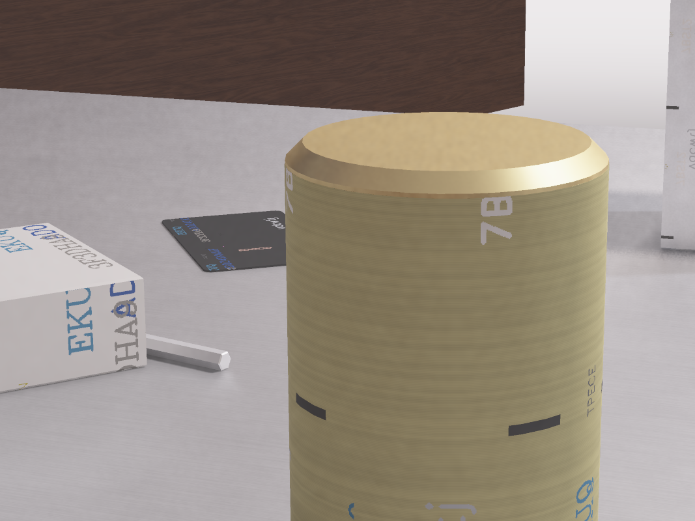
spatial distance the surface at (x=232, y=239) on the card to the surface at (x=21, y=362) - 0.19 meters
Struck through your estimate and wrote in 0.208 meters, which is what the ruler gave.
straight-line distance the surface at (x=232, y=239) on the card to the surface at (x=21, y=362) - 0.208 meters
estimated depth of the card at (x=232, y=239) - 0.826 meters
